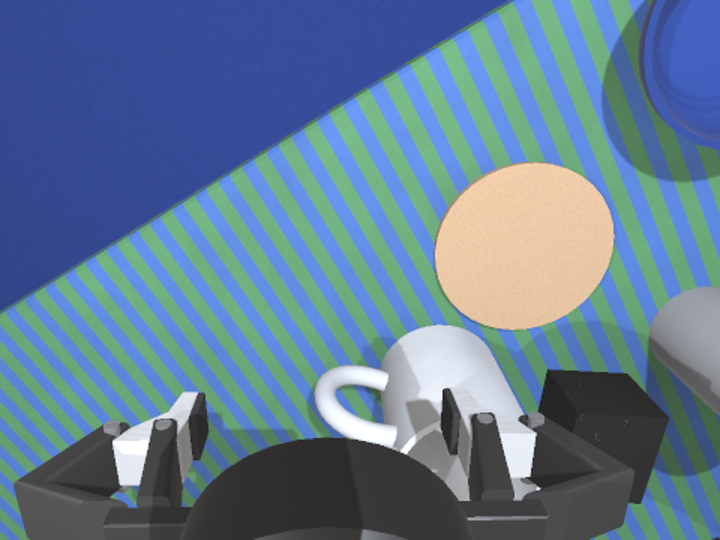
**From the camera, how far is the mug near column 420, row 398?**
23.5cm

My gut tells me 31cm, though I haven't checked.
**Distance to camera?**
23.5cm

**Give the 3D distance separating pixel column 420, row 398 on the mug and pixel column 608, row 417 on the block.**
9.9cm

